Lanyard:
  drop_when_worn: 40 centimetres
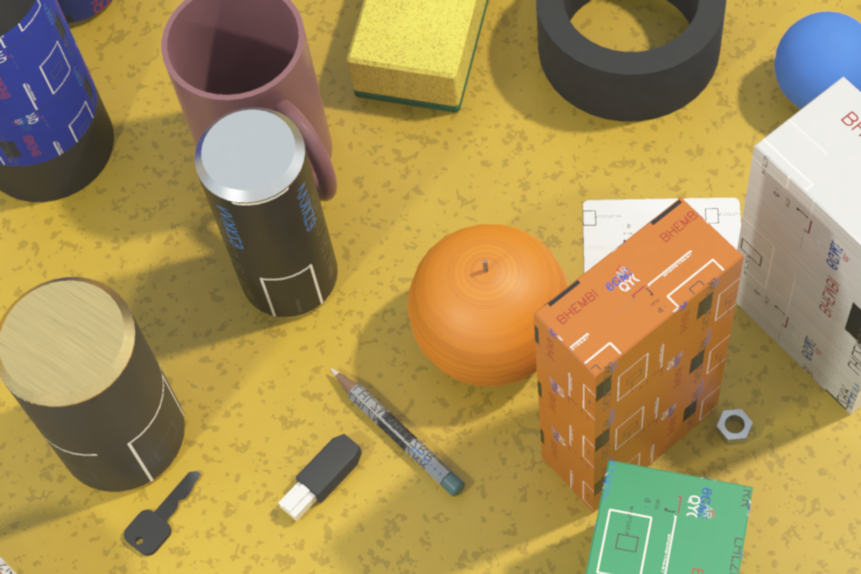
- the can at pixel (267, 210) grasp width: 5.1 centimetres
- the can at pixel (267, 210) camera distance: 83.1 centimetres
